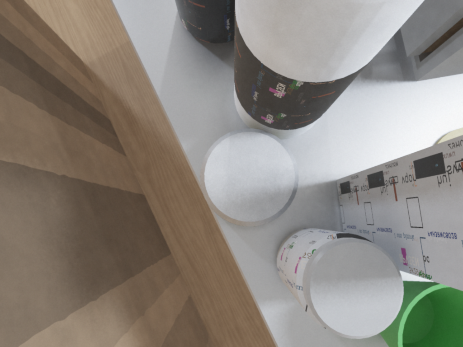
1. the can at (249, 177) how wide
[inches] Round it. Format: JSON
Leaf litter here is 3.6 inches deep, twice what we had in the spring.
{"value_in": 3}
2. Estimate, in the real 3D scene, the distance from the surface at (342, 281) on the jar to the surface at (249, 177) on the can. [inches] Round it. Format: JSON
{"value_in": 5}
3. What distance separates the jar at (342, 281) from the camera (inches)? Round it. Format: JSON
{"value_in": 9}
